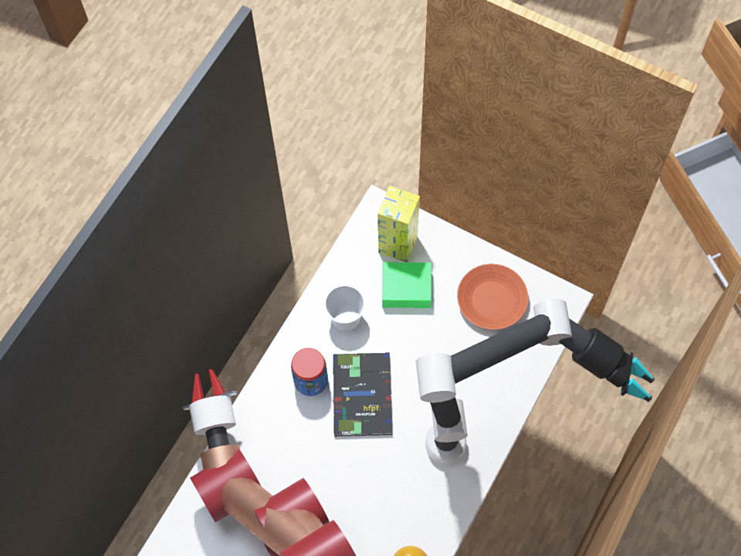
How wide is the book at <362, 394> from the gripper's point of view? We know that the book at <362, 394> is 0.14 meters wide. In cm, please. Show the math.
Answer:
Real size = 14.0 cm, as given
There's nothing to calculate: the width is 14.0 cm.
